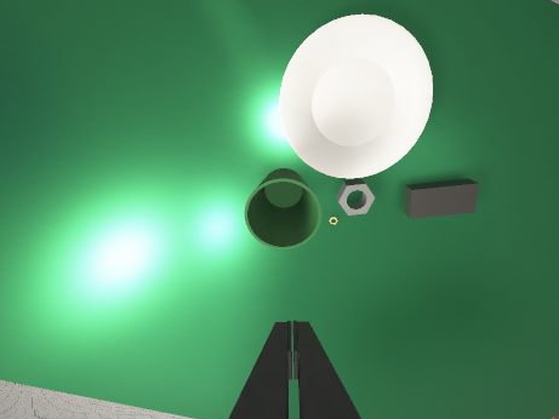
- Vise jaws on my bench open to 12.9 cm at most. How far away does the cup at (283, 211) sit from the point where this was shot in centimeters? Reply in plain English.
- The cup at (283, 211) has a depth from the camera of 36.4 centimetres.
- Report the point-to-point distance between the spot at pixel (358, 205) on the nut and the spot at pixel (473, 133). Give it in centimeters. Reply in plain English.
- The 3D distance between the spot at pixel (358, 205) on the nut and the spot at pixel (473, 133) comes to 15.6 centimetres.
